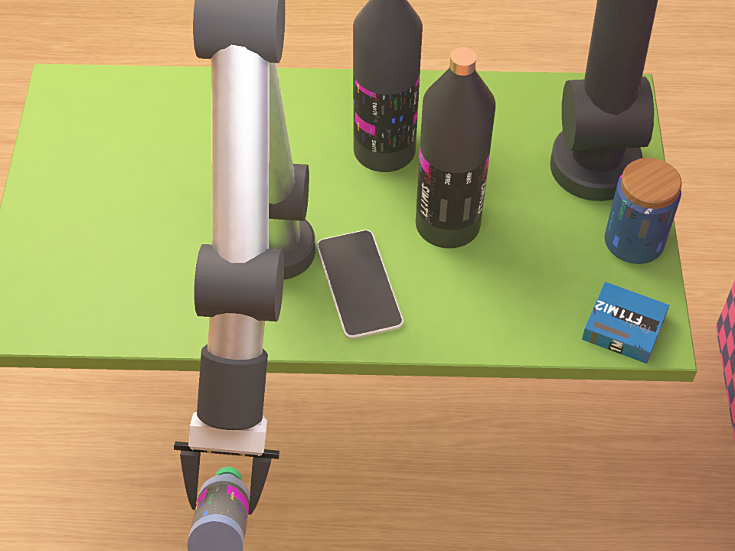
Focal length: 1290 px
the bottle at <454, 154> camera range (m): 1.6
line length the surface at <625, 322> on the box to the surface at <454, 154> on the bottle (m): 0.3
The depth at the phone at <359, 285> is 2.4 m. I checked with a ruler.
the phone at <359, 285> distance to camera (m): 2.4
